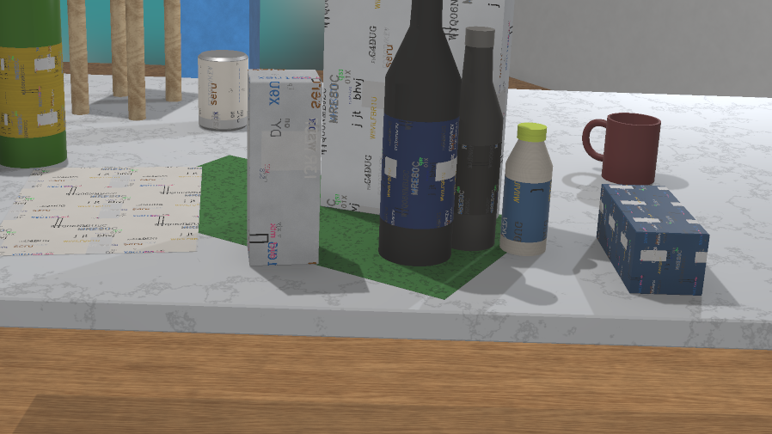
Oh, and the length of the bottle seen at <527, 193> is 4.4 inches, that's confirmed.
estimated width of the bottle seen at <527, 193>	1.5 inches.
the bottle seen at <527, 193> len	4.4 inches.
